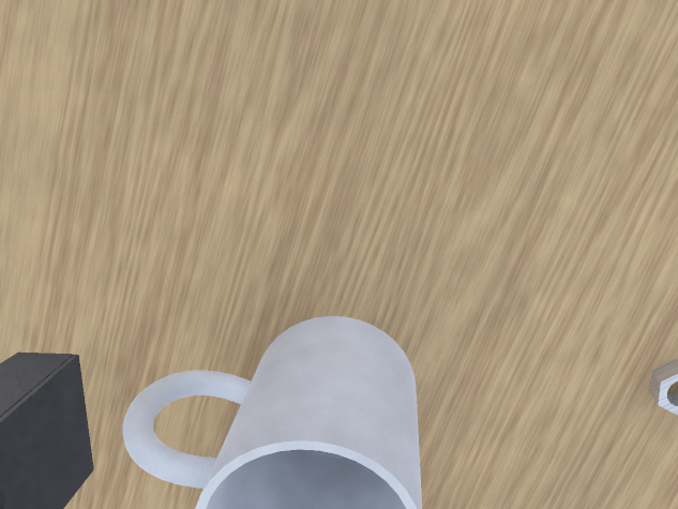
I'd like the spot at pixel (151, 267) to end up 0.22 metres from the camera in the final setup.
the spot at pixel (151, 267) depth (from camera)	0.27 metres
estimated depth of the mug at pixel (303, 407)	0.2 metres
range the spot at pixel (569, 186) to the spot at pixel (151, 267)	0.18 metres
